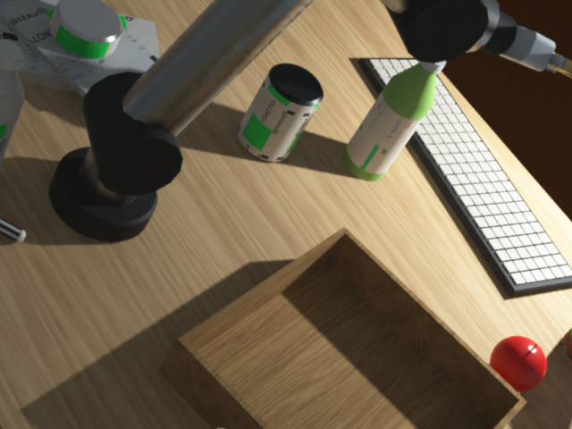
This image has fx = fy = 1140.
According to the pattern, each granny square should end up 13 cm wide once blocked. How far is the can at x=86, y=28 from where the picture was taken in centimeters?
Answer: 136.6 cm.
